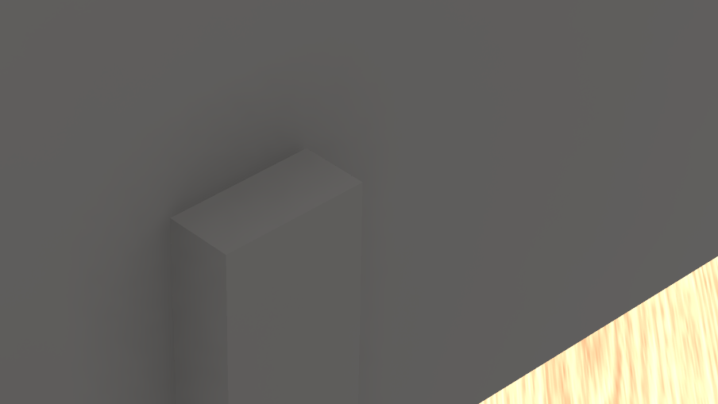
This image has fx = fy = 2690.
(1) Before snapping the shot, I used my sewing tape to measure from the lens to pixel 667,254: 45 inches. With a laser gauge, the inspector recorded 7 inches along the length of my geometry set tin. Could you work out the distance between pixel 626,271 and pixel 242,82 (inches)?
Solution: 11.1
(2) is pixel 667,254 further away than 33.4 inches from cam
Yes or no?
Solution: Yes
